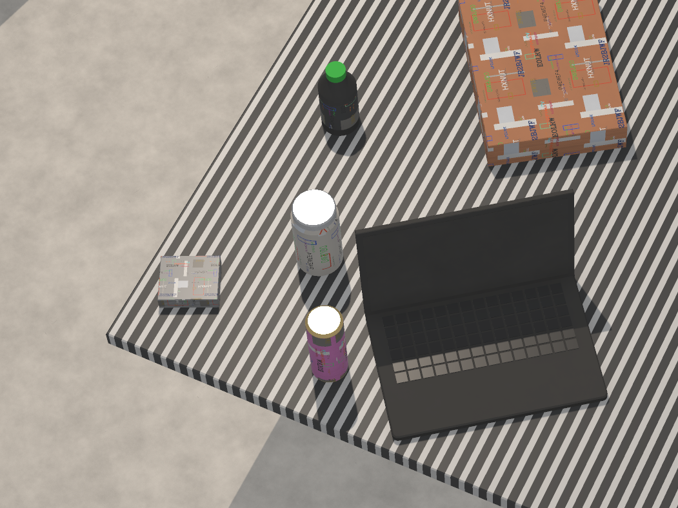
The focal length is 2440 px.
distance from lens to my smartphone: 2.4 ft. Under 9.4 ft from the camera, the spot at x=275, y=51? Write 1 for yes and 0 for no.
0
